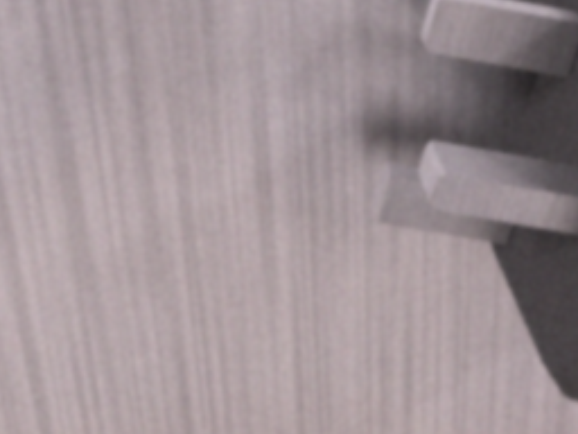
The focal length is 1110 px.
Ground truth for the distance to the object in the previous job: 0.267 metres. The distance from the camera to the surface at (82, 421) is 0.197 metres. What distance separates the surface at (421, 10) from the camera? That's 0.165 metres.
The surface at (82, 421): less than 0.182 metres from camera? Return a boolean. False
